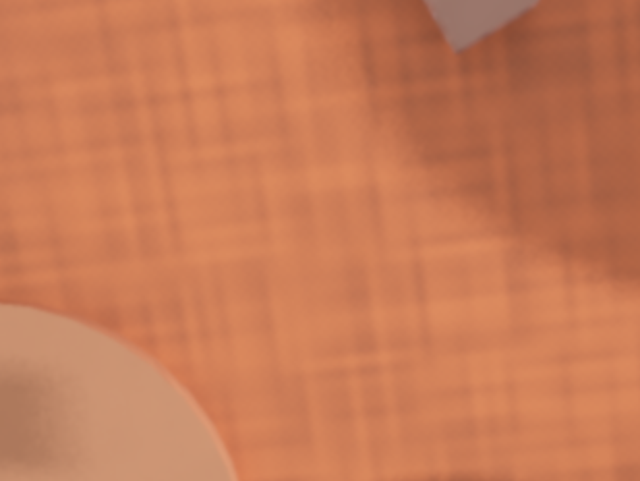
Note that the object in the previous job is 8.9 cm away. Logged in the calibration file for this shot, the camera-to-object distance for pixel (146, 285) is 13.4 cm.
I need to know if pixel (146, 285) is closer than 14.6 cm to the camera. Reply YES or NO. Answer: YES.
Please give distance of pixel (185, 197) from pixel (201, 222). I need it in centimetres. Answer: About 0.4 cm.
